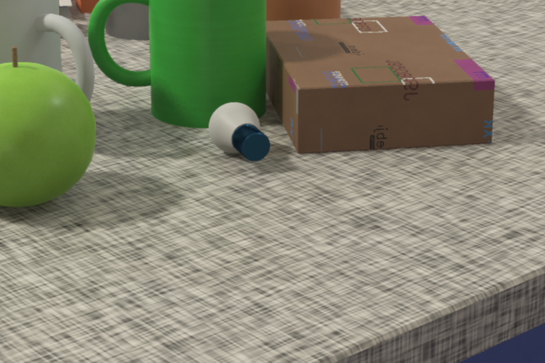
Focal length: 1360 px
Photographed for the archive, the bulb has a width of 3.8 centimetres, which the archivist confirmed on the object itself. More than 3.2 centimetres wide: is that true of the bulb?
yes
